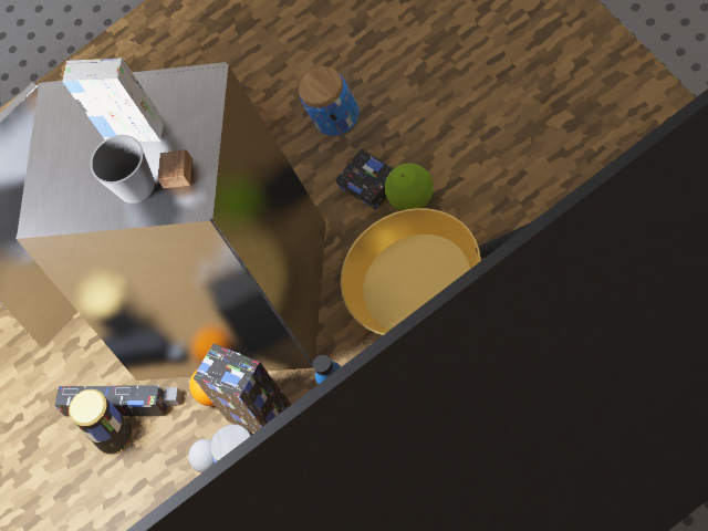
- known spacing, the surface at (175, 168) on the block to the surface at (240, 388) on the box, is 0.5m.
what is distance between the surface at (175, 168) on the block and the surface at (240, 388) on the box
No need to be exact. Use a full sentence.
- The segment joining the surface at (175, 168) on the block and the surface at (240, 388) on the box has a length of 0.5m.
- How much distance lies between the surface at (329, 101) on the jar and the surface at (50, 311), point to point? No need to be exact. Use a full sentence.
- The straight-line distance between the surface at (329, 101) on the jar and the surface at (50, 311) is 0.7m.
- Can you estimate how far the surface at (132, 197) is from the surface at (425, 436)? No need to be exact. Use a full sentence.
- The direct distance between the surface at (425, 436) and the surface at (132, 197) works out to 0.7m.
